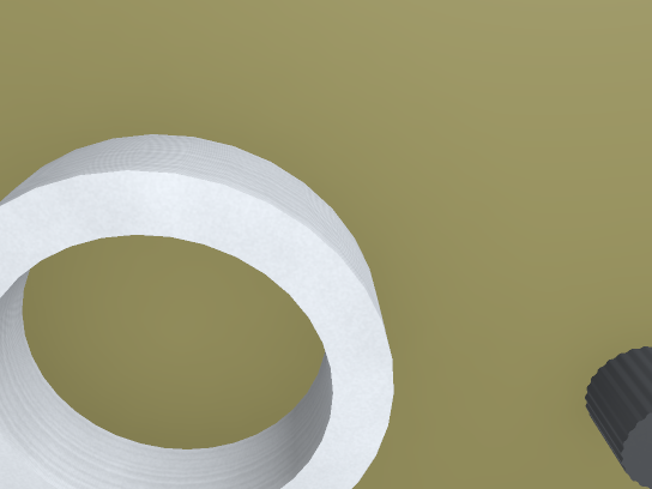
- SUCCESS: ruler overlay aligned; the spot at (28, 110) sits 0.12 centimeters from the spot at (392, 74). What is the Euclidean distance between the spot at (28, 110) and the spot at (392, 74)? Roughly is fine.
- About 8 centimeters, going by the photo. Is 0.12 centimeters a typo?
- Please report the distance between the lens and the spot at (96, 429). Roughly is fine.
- 17 centimeters
